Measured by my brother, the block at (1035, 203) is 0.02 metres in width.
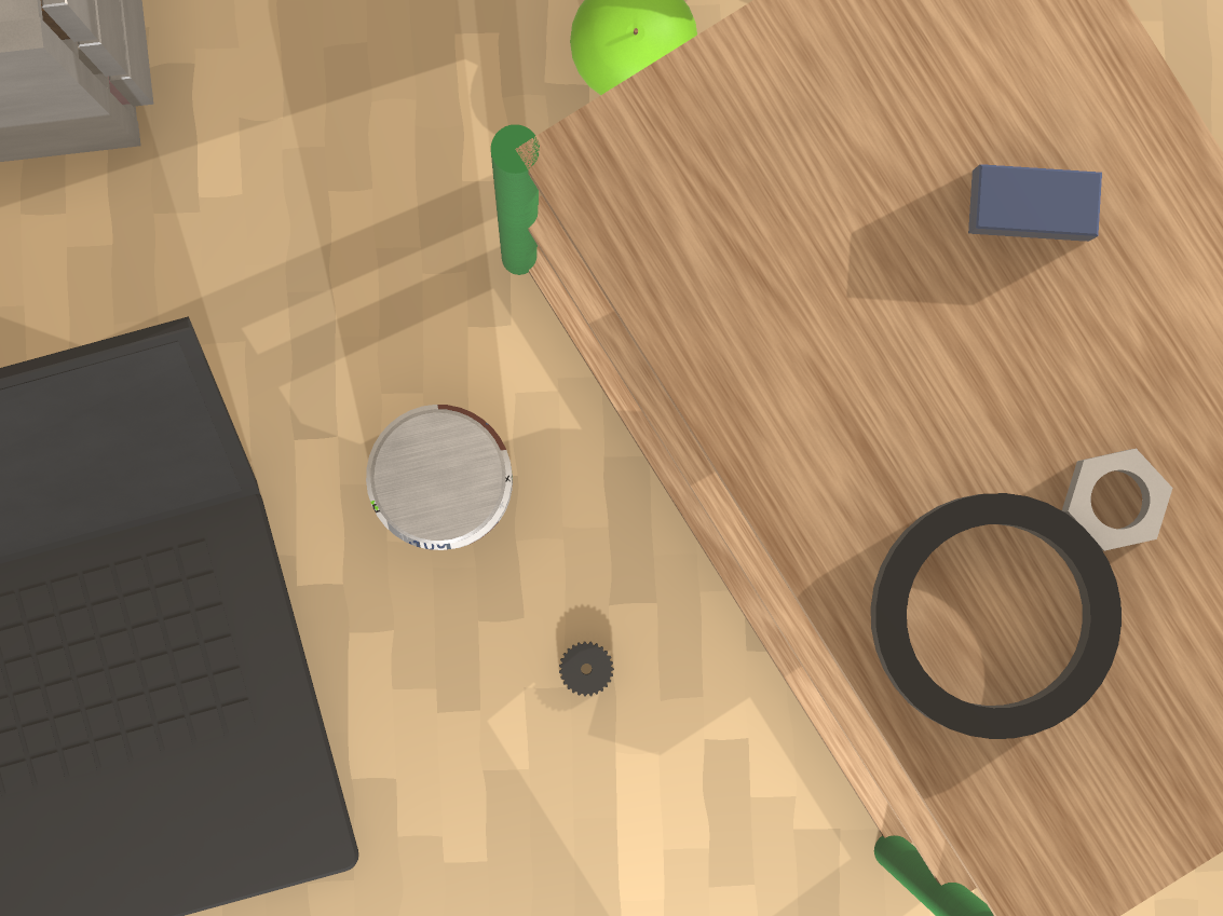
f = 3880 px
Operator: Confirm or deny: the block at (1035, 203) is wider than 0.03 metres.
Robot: no
